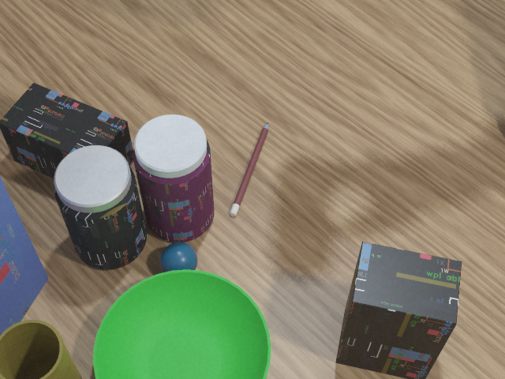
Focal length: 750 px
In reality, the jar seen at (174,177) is 8 centimeters wide.
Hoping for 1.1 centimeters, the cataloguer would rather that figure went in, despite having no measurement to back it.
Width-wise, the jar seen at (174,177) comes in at 8 centimeters.
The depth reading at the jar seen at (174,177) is 78.3 centimeters.
